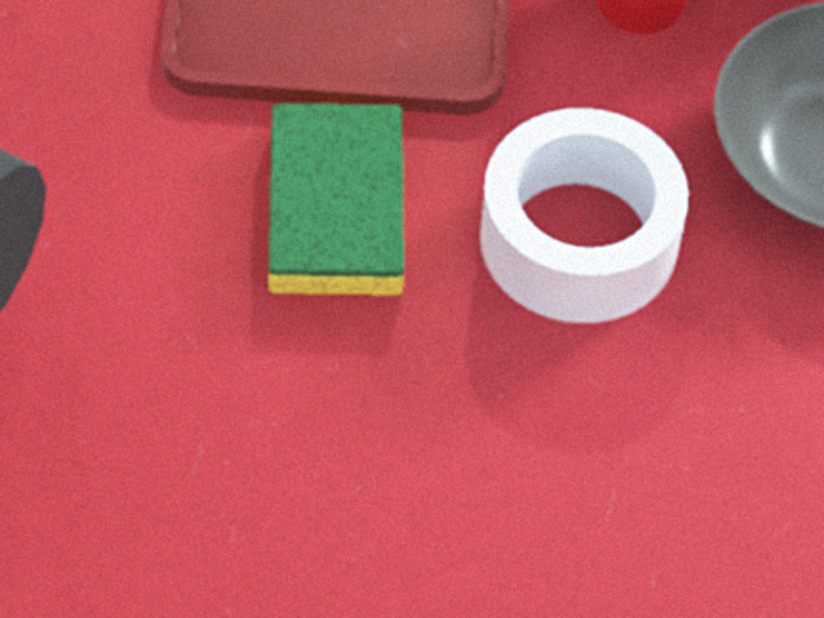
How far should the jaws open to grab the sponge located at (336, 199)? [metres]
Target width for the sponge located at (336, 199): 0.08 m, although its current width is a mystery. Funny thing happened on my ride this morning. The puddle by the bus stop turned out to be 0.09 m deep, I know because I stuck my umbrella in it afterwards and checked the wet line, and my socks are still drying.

0.07 m.

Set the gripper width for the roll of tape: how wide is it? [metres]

0.11 m.

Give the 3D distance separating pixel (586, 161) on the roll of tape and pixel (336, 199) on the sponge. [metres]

0.14 m.

